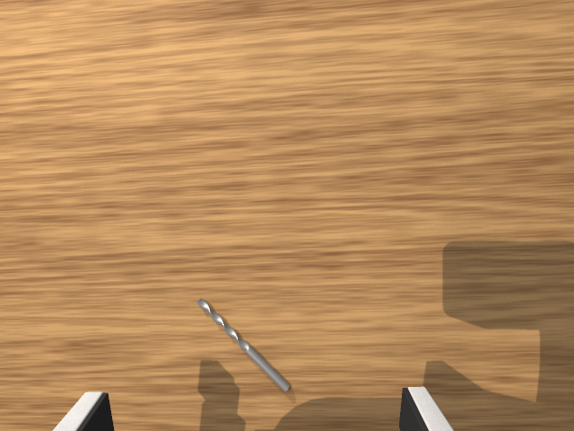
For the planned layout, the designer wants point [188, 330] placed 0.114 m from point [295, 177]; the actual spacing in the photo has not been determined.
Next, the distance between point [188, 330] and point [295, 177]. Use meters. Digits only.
0.095
